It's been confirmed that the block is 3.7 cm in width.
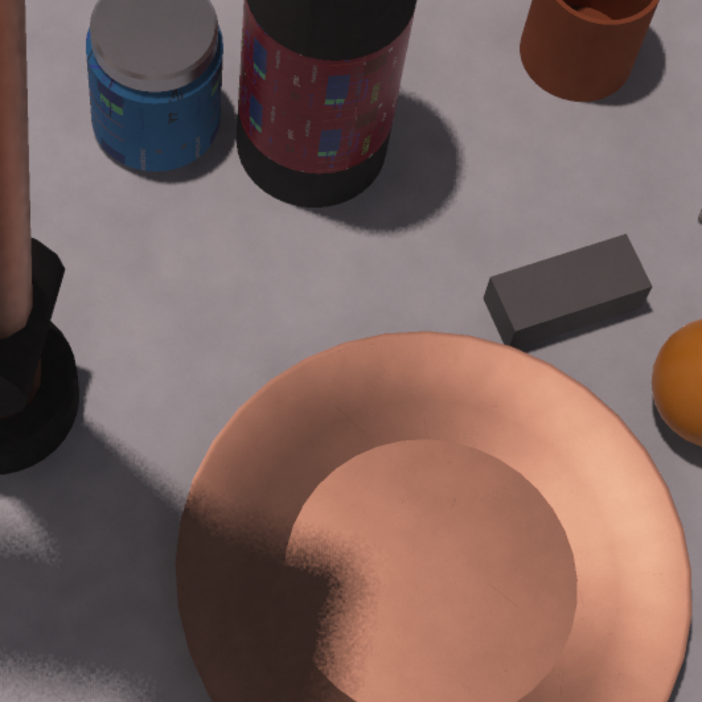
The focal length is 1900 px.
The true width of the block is 3.7 cm.
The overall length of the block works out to 8 cm.
